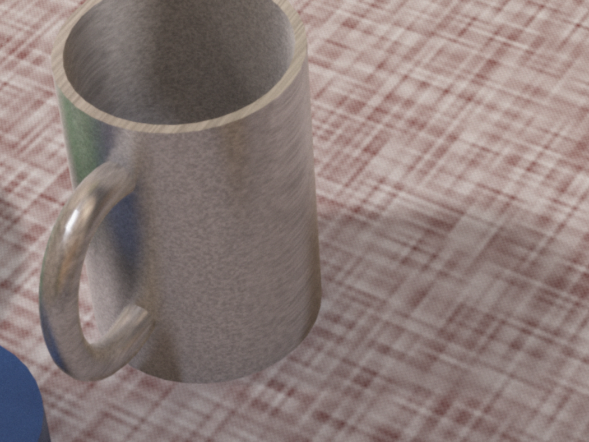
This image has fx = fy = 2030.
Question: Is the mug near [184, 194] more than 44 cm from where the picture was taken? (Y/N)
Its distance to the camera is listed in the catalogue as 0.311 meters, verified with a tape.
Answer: N

